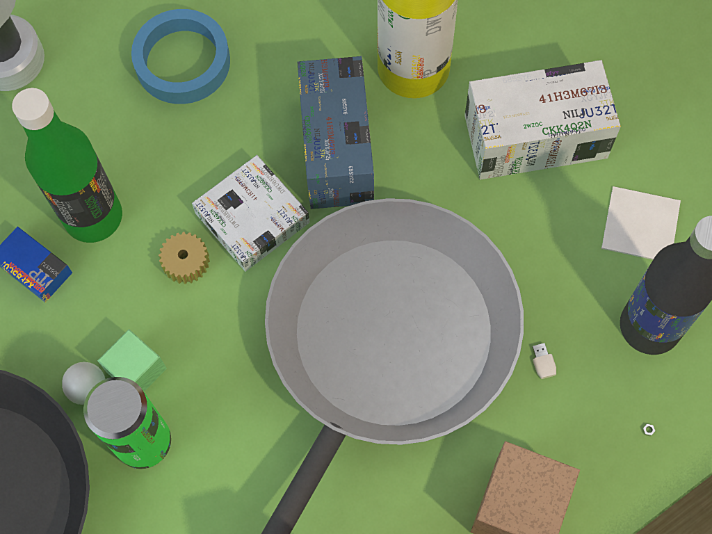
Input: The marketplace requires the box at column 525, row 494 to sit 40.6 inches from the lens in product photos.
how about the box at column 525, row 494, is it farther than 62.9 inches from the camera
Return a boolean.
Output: false
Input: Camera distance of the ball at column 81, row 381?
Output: 43.3 inches
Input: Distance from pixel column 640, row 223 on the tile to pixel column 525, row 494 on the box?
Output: 12.6 inches
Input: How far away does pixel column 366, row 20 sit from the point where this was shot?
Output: 50.3 inches
